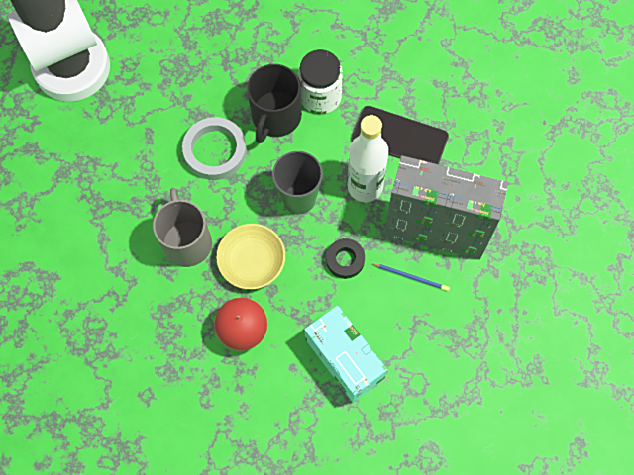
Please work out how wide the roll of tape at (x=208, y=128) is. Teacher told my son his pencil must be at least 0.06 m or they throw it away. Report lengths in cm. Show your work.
Distance from the camera ≈ 159.1 cm
Edges: (185, 158), (244, 138)
Size in the image = √((244 - 185)² + (158 - 138)²) = 62 px
Focal length ≈ 960 px
Actual size = distance from the camera · size in the image / focal length = 159.1 · 62 / 960 = 10.3 cm
